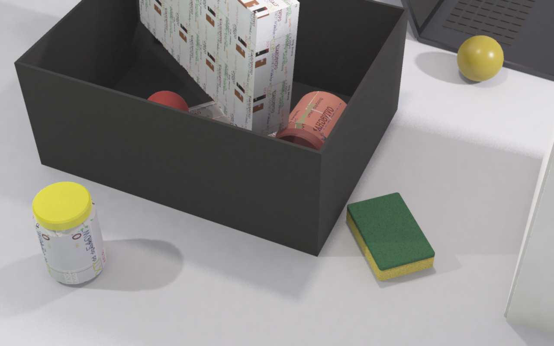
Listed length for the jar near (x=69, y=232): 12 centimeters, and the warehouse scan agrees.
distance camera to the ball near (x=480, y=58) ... 124 centimeters
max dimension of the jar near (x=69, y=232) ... 12 centimeters
